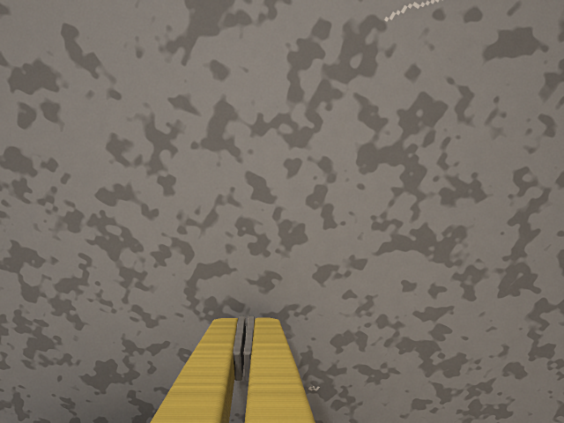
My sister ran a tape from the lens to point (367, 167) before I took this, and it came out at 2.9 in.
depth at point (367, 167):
2.9 in
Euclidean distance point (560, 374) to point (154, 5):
5.1 in
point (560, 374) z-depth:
3.7 in
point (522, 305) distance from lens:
3.4 in
